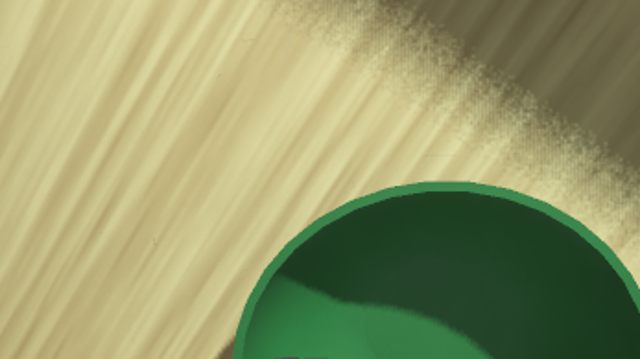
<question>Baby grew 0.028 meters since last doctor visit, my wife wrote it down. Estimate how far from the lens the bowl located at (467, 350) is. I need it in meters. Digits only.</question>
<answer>0.255</answer>
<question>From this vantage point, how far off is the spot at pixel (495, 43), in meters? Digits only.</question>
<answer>0.23</answer>
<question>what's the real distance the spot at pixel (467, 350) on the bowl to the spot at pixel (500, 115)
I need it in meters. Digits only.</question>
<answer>0.089</answer>
